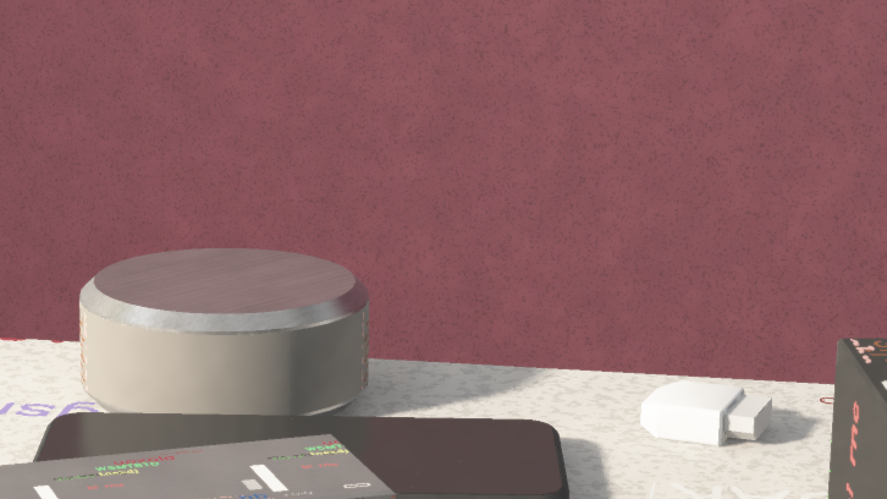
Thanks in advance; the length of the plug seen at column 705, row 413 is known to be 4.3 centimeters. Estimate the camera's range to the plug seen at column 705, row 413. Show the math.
Actual size = 4.3 cm (given)
Edges: (641, 406), (769, 421)
Size in the image = sqrt((769 - 641)^2 + (421 - 406)^2) = 129 px
Focal length ≈ 2720 px
Distance = focal length * actual size / size in the image = 2720 * 4.3 / 129 = 90.7 cm
